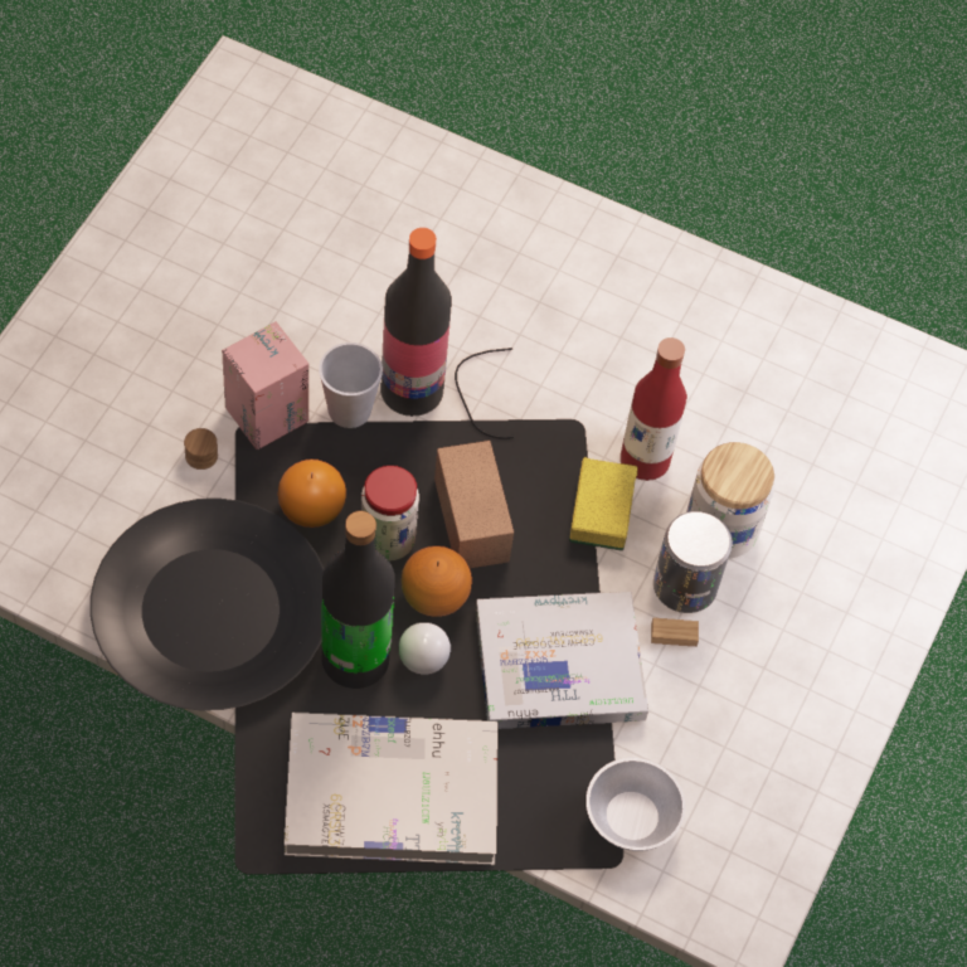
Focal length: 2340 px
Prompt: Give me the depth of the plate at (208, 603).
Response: I'd say 2.64 metres.

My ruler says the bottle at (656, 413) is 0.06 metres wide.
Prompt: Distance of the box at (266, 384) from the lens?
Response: 2.71 metres.

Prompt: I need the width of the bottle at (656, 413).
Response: 0.06 metres wide.

